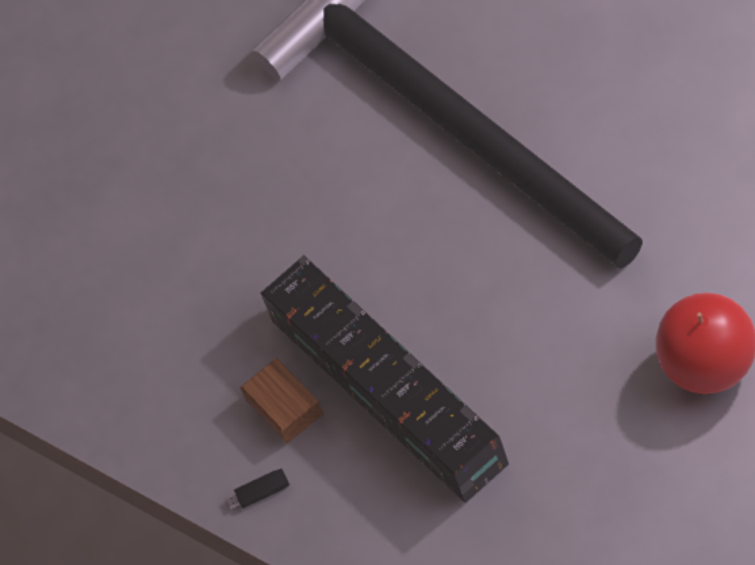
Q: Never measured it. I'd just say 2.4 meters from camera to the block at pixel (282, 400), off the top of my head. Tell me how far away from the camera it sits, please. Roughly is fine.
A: 2.8 meters
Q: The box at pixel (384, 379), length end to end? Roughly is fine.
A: 0.2 meters
